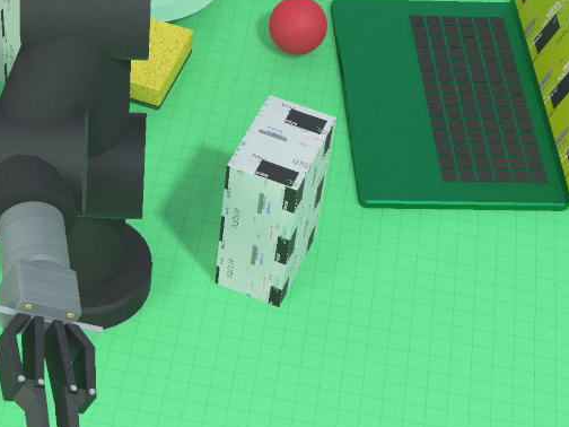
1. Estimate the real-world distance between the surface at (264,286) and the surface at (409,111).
30.9 centimetres.
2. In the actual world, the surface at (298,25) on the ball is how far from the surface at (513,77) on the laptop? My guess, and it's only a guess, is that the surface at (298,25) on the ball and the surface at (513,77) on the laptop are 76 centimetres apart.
25 centimetres.
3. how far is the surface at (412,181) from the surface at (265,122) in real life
24.4 centimetres.
